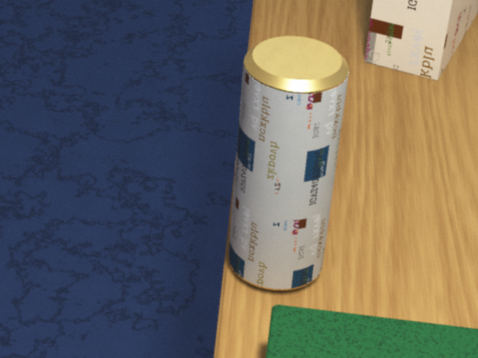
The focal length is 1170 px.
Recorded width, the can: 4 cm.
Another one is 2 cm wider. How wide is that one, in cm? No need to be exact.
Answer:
6 cm.
